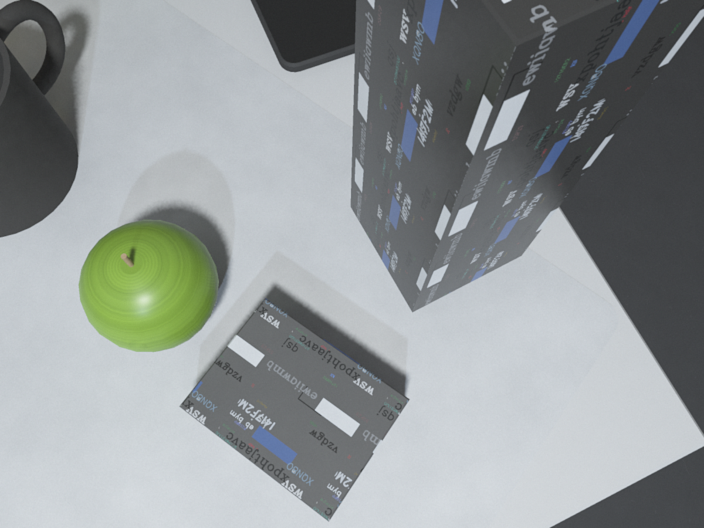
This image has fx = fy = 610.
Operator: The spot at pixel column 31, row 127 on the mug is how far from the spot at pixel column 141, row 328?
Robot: 12 cm.
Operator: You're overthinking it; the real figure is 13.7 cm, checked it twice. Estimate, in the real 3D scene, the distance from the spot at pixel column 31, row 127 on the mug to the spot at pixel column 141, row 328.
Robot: 13.7 cm.
